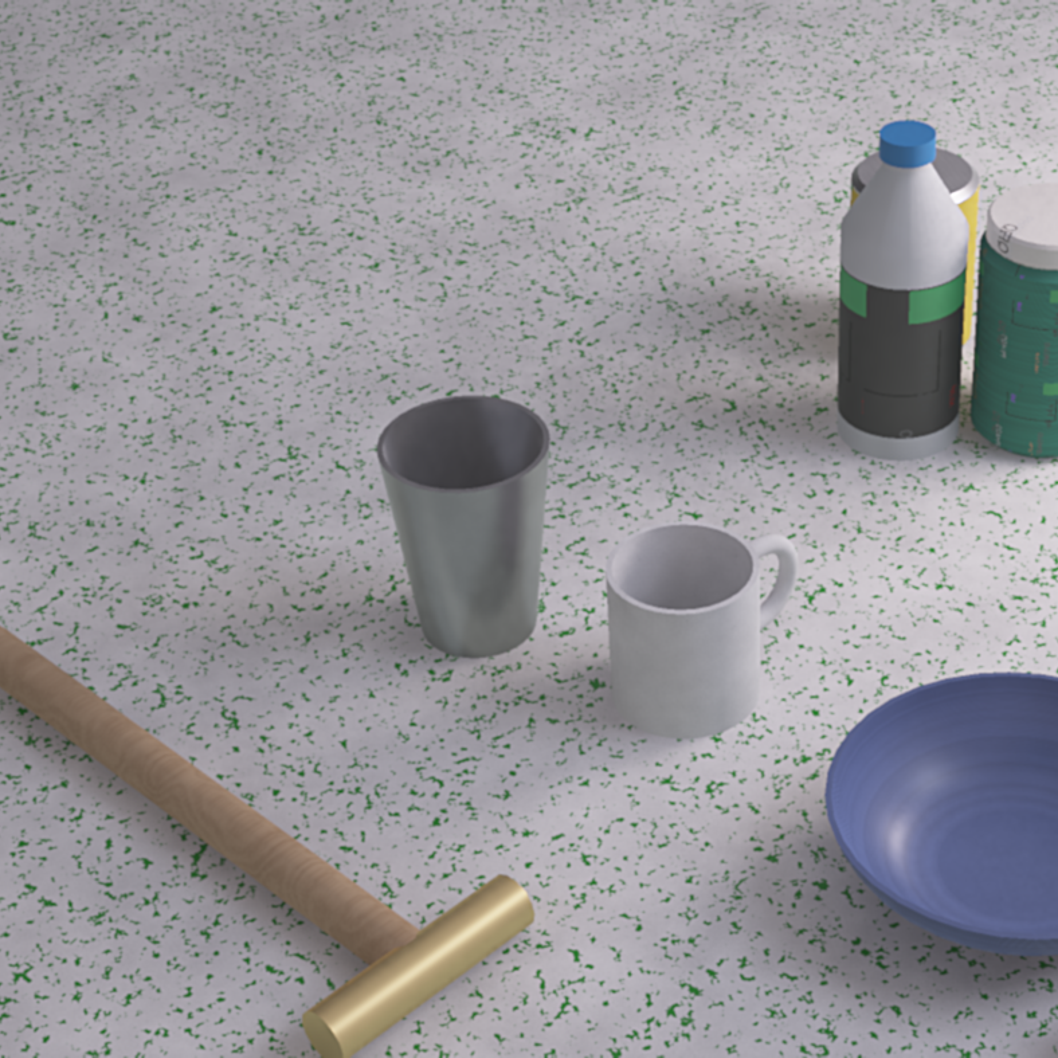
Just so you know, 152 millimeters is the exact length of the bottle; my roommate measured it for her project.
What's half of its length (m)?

0.076 metres

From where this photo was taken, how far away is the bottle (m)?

1.061 metres

